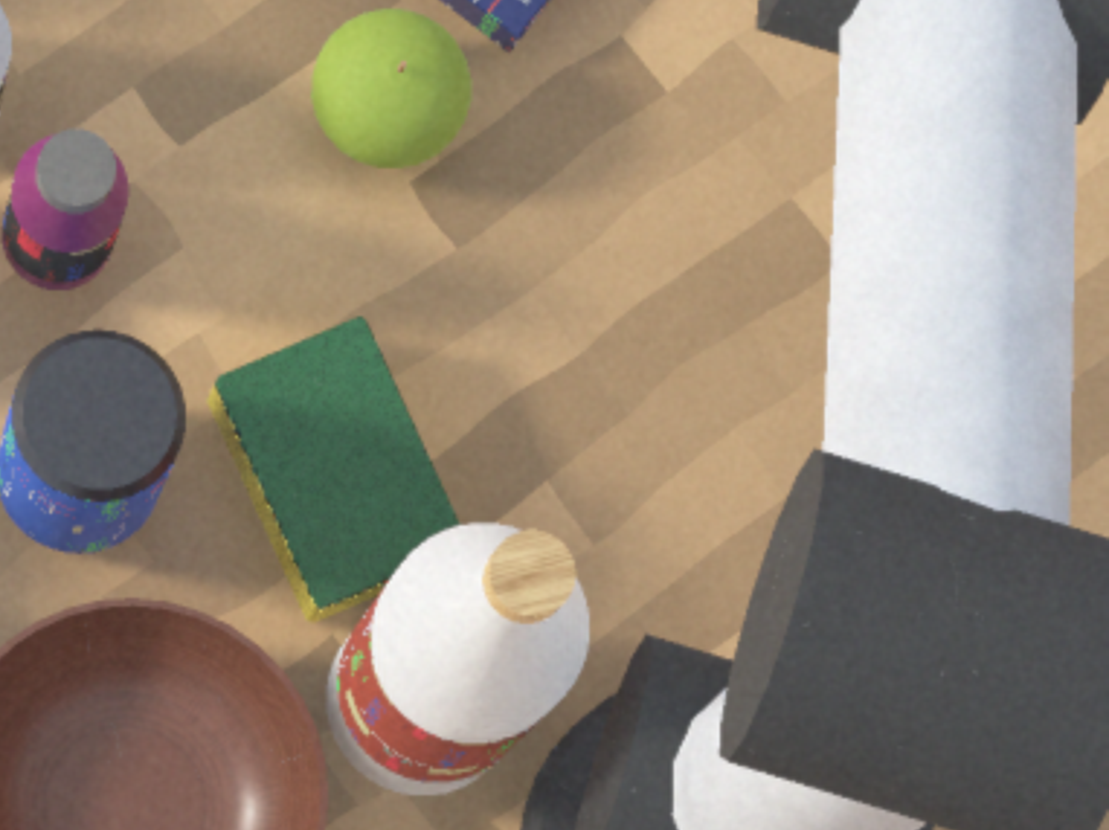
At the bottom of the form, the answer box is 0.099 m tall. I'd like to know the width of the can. 0.06 m
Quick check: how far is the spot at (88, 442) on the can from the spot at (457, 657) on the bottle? Around 0.19 m, point to point.
